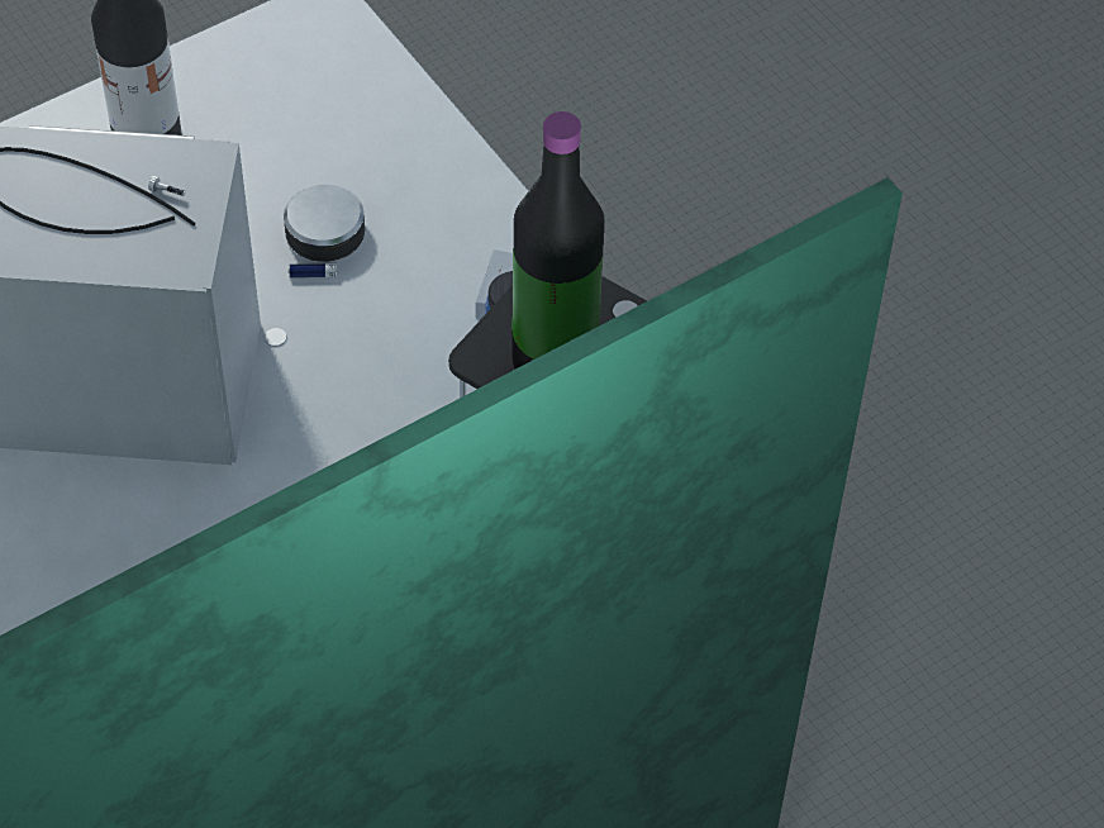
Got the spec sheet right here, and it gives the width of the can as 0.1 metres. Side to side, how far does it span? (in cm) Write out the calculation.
Actual size: about 10.0 cm (as stated)
There's nothing to calculate: the width is 10.0 cm.
